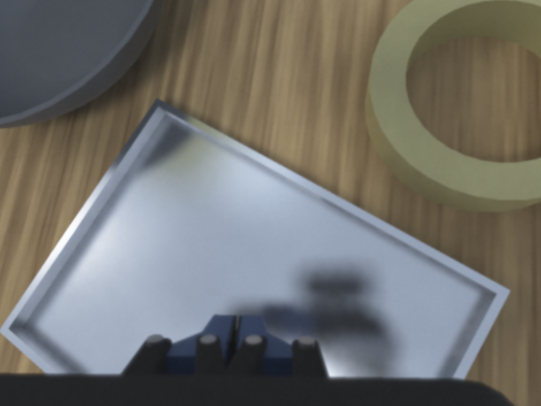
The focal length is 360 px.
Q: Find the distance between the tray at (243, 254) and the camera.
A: Roughly 0.174m
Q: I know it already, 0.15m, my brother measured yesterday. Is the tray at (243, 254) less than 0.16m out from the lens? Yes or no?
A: Yes
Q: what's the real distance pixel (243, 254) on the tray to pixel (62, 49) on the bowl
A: Roughly 0.148m
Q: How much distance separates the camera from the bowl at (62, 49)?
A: Roughly 0.19m
